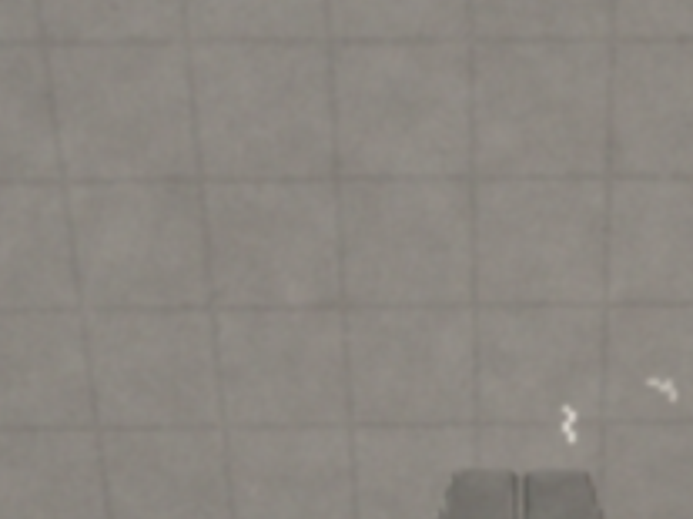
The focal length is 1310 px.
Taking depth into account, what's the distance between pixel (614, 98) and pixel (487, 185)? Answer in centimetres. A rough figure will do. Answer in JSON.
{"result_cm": 2}
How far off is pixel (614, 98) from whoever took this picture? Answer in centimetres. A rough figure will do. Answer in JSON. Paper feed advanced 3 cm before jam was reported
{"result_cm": 16}
